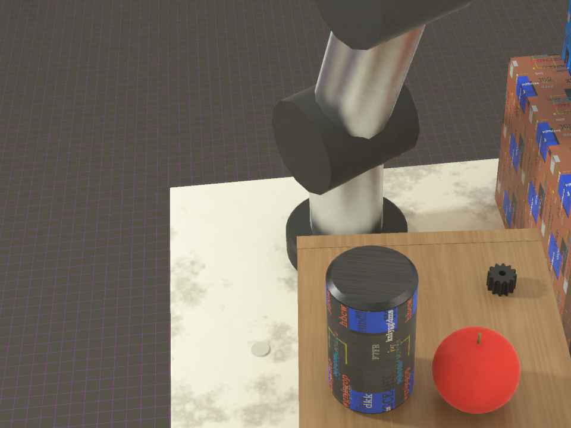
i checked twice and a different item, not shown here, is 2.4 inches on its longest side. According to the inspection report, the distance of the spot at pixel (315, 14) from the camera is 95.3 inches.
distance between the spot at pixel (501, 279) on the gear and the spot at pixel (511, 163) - 8.9 inches
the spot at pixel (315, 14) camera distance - 95.3 inches
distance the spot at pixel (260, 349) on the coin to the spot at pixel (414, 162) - 48.8 inches
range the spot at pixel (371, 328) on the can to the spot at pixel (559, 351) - 5.5 inches
